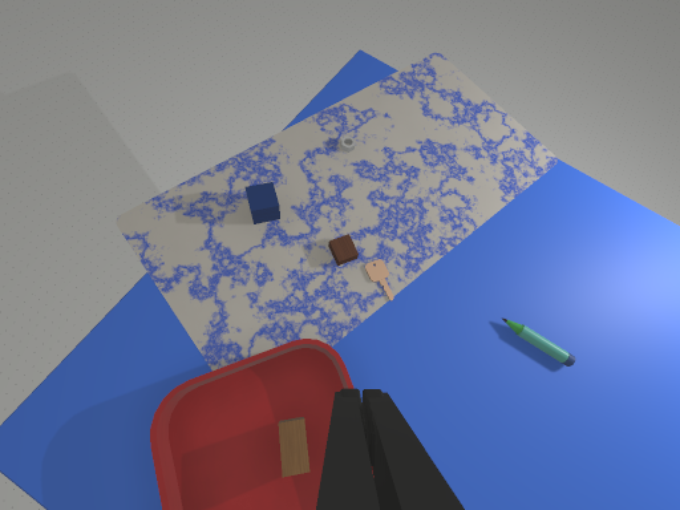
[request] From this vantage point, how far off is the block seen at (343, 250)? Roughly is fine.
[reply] around 43 cm
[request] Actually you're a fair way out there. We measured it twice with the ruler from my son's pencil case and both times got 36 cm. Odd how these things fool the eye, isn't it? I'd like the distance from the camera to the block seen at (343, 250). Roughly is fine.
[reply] 36 cm
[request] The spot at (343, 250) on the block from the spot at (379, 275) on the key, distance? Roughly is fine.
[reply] around 5 cm
